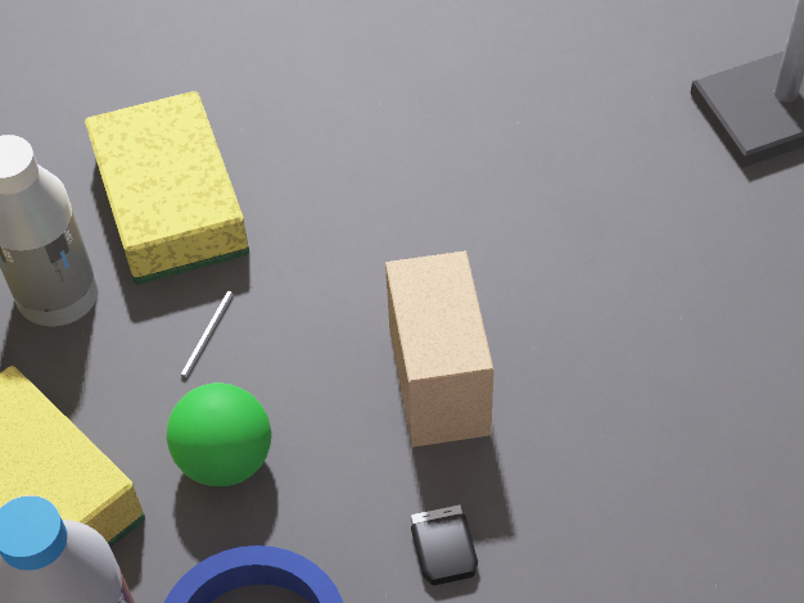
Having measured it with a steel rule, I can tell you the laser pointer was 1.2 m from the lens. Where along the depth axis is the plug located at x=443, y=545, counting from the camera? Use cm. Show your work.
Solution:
Actual size ~ 3.0 cm
Edge pixels: (416, 552), (470, 539)
Size in pixels = sqrt((470 - 416)**2 + (552 - 539)**2) = 56 px
Focal length ~ 1480 px
Depth = focal length * actual size / size in pixels = 1480 * 3.0 / 56 = 79.3 cm
